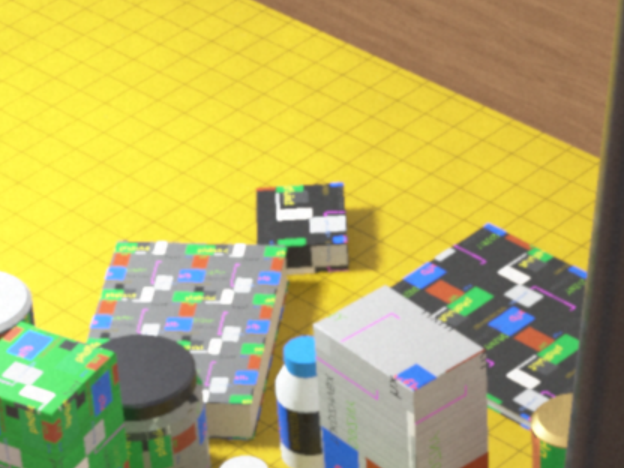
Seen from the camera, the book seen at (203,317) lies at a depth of 2.25 meters.
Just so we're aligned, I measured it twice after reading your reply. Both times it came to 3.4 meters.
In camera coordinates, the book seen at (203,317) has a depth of 3.4 meters.
